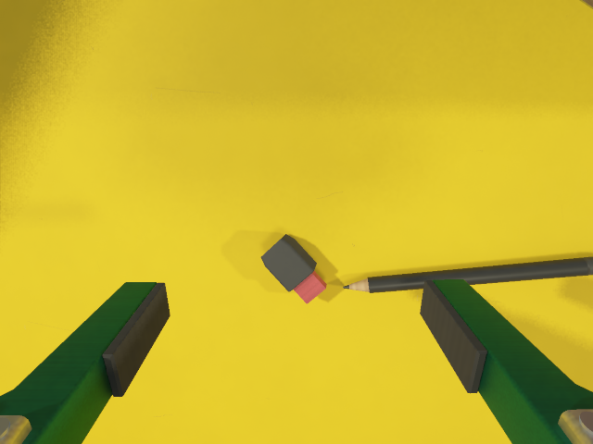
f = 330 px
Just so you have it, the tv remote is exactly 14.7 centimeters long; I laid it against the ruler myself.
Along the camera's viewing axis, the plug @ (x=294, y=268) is 19.3 centimeters out.
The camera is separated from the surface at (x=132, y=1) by 20.2 centimeters.
